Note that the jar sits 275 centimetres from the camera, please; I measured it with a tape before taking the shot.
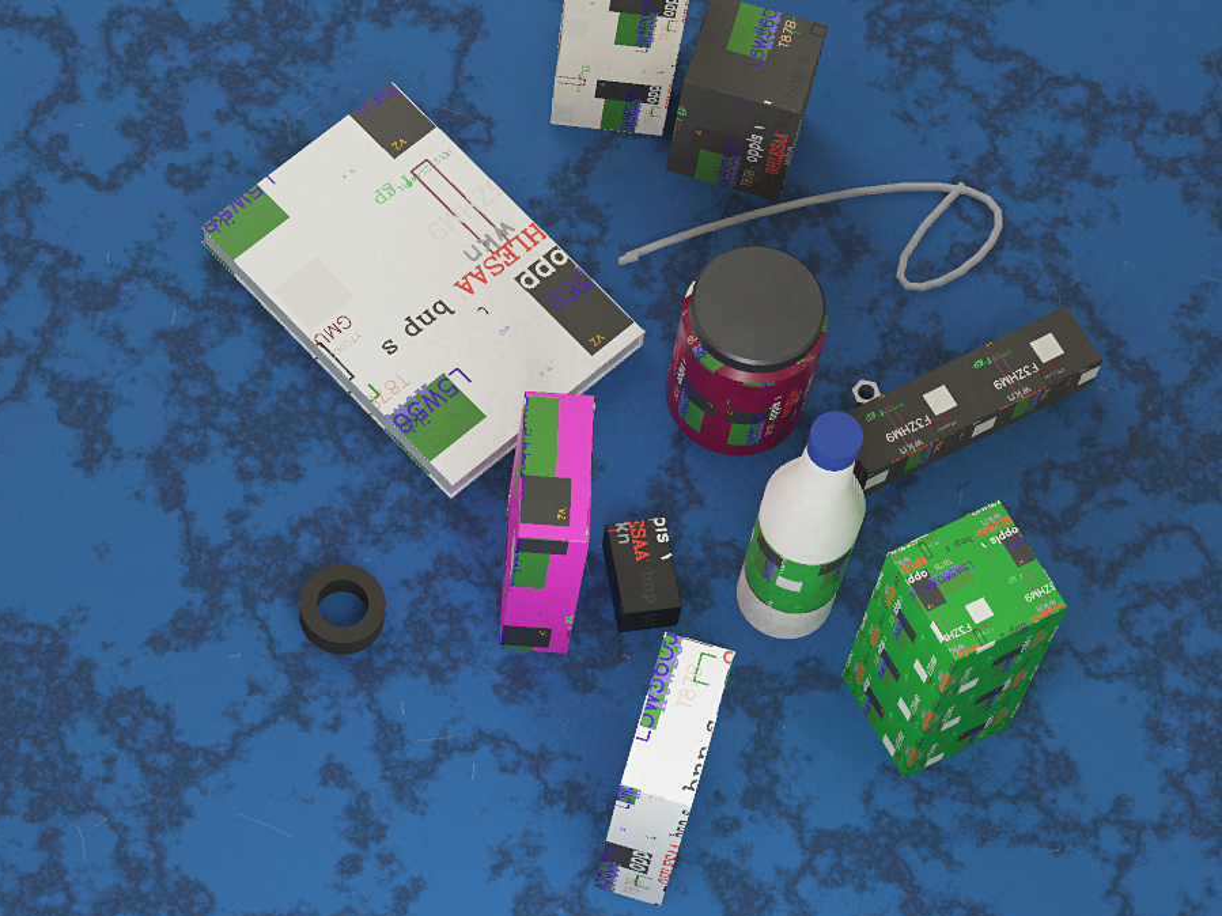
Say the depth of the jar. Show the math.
Distance from the camera = 275.0 cm (given)
There's nothing to calculate: the depth is 275.0 cm.
